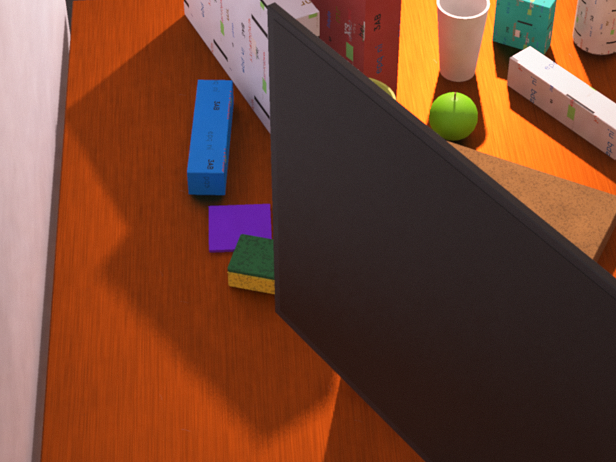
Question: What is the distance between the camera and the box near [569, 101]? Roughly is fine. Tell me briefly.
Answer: About 191 centimeters from the camera.

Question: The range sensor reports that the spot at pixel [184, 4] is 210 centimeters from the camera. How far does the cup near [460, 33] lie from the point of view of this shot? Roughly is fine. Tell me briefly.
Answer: Depth: 194 centimeters.

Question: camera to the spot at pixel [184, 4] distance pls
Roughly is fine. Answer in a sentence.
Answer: It's 210 centimeters, as stated.

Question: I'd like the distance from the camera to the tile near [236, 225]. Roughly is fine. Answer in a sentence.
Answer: That's 182 centimeters.

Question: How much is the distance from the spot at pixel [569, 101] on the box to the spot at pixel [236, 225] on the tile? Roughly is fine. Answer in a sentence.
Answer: I get 45 centimeters.

